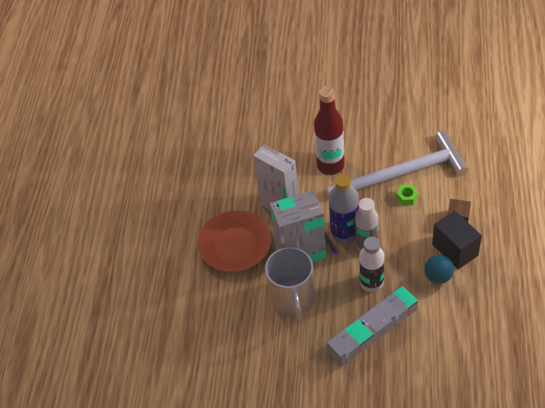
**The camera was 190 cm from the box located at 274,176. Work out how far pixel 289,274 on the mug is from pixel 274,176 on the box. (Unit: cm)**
20 cm

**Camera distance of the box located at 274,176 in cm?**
190 cm

